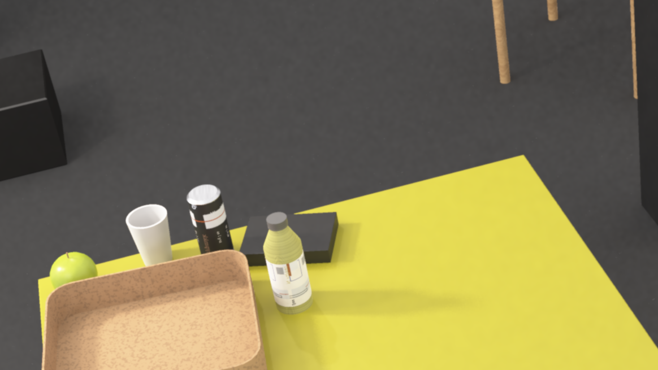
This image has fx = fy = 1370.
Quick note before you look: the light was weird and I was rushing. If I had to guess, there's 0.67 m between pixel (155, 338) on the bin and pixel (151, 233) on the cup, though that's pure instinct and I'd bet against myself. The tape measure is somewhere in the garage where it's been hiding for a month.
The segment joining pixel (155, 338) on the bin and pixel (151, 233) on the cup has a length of 0.19 m.
